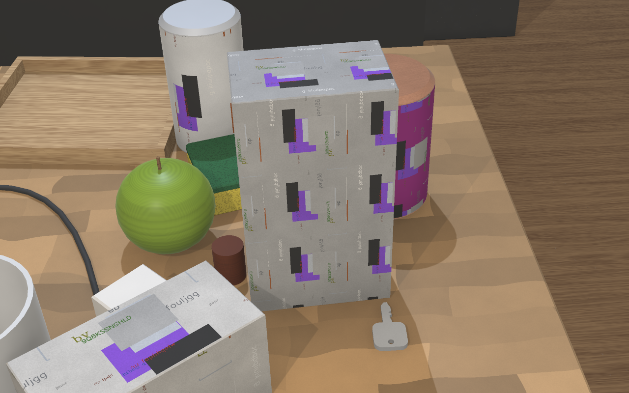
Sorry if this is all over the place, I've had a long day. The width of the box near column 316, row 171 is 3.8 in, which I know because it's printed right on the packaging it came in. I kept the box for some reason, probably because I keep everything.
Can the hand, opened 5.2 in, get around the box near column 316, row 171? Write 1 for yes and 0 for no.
1
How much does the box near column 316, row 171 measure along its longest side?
Approximately 7 in
